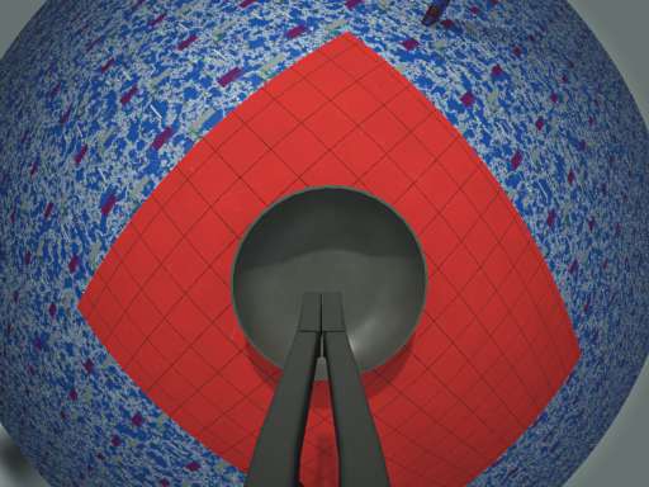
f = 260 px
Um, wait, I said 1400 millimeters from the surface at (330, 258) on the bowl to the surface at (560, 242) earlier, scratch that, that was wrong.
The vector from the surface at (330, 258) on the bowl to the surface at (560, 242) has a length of 1543 millimeters.
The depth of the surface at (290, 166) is 264 millimeters.
